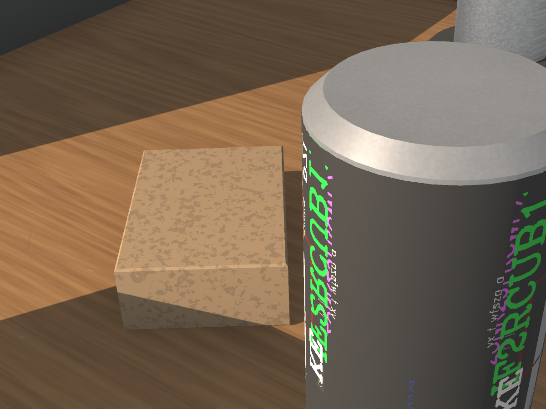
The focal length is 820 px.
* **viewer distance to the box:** 29.5cm
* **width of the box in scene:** 6cm
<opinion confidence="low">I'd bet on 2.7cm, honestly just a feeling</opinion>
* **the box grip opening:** 6cm
